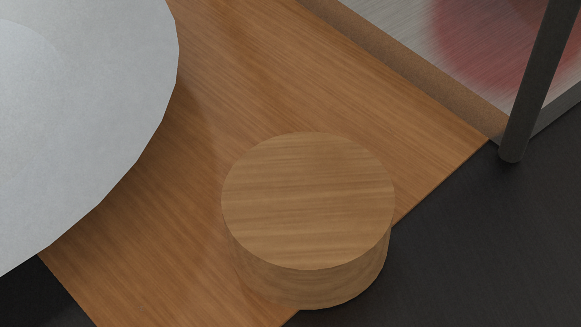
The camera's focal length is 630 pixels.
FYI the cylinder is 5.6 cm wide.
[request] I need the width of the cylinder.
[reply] 5.6 cm
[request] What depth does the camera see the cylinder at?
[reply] 20.8 cm
